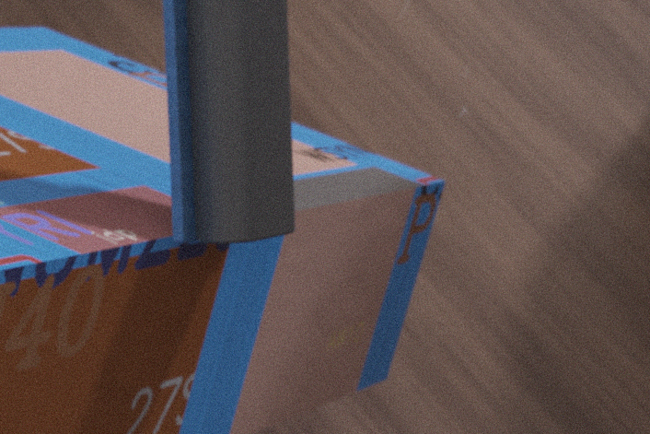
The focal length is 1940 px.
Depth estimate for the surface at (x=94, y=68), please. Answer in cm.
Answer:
roughly 34.6 cm
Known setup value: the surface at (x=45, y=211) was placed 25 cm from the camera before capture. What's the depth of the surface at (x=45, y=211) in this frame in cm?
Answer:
25 cm
